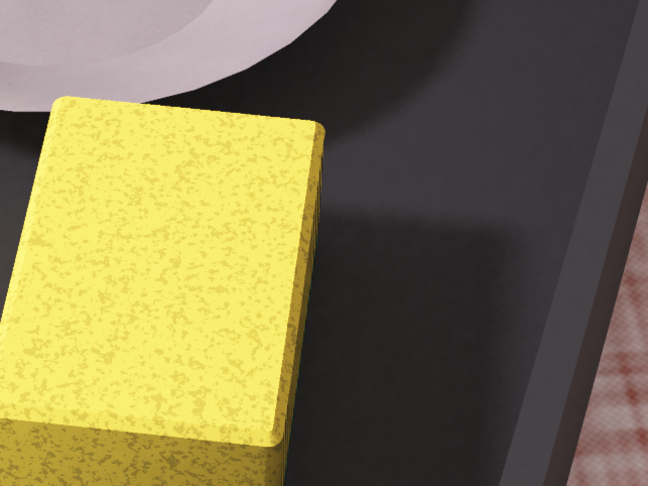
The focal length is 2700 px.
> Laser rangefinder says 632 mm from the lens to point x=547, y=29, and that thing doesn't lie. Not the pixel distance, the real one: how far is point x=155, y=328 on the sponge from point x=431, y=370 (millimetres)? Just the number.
71
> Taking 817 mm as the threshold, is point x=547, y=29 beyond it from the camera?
nope
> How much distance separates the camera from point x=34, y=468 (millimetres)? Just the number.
509
